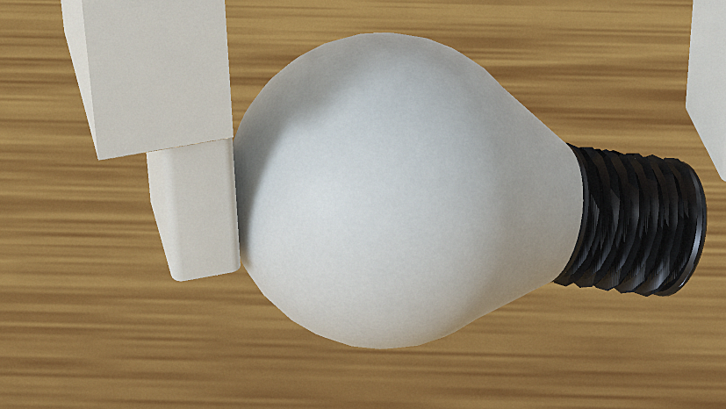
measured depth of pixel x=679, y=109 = 71.9 cm.
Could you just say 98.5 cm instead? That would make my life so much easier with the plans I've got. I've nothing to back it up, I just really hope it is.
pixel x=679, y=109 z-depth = 71.9 cm.
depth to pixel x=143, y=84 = 45.7 cm.
